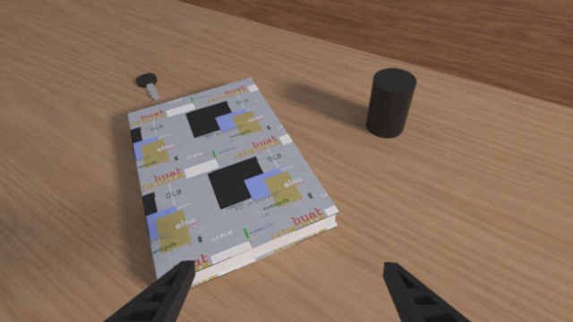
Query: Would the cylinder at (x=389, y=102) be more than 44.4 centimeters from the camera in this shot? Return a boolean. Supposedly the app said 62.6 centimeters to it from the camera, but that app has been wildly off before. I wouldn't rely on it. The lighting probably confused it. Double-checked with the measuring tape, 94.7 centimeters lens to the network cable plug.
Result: false
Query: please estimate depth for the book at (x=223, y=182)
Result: 26.6 centimeters
